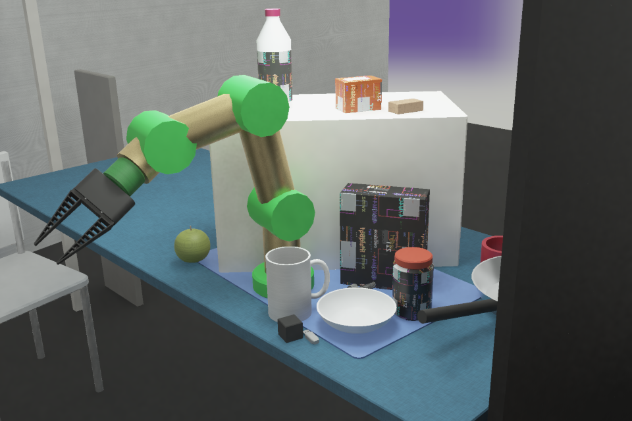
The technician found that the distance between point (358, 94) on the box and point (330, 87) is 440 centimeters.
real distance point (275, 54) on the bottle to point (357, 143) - 24.6 centimeters
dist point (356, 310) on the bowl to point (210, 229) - 53.9 centimeters
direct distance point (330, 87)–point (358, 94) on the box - 440 centimeters
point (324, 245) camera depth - 138.1 centimeters
